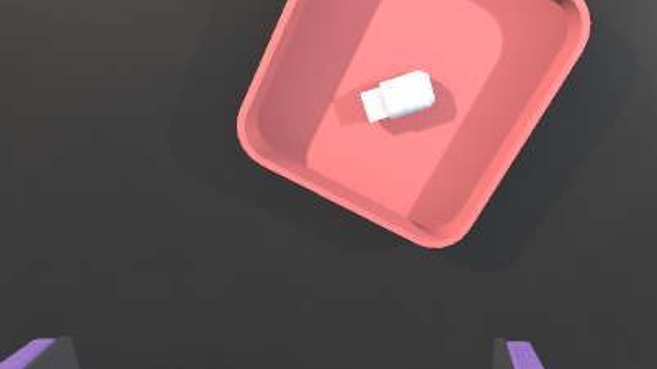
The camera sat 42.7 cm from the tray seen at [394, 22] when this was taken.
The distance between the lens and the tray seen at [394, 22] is 42.7 cm.
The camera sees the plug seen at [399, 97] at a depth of 42.6 cm.
